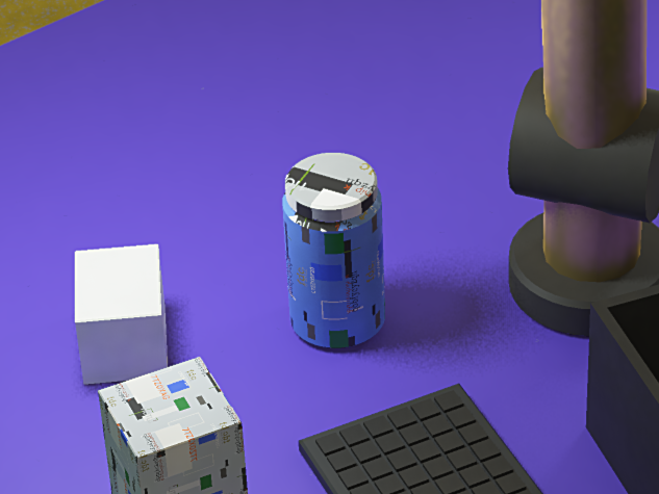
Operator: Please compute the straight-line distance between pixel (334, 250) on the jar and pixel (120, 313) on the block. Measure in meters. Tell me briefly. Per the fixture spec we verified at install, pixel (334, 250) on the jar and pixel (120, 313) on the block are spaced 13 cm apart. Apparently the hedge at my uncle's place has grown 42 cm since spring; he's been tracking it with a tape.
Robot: Straight line: 0.13 m.
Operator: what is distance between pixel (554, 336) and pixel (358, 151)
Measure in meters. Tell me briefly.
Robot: 0.22 m
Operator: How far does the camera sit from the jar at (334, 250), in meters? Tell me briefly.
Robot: The camera is 1.39 m from the jar at (334, 250).
